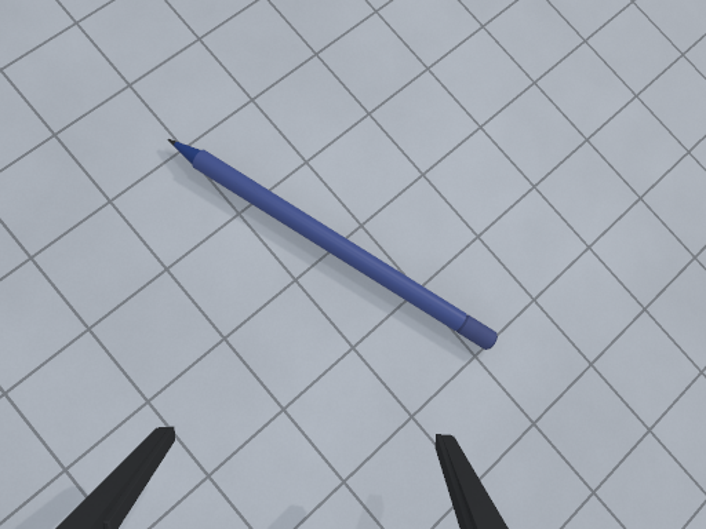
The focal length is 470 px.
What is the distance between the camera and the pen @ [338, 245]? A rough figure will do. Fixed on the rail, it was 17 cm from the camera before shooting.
17 cm
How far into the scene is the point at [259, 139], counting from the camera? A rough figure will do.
18 cm
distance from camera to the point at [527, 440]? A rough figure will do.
17 cm
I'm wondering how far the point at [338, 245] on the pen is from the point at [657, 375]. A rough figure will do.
14 cm
